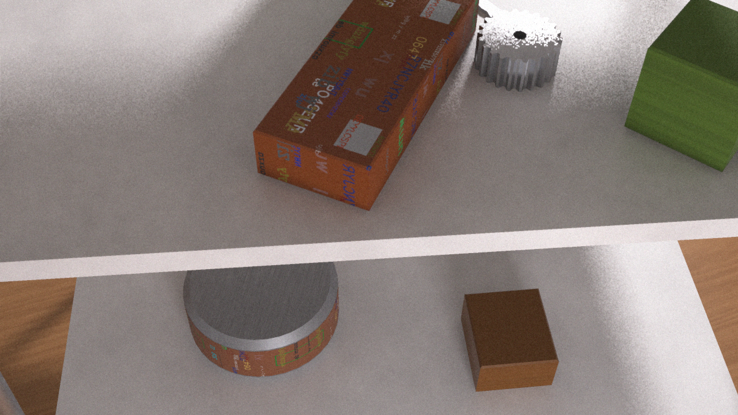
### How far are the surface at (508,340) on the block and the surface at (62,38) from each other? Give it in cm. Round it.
27 cm.

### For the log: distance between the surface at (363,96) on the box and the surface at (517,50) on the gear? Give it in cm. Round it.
8 cm.

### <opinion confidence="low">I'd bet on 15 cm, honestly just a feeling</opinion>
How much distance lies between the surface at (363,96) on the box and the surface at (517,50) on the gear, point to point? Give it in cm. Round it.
8 cm.

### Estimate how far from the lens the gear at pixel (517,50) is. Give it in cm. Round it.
39 cm.

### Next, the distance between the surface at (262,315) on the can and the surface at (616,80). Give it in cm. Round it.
22 cm.

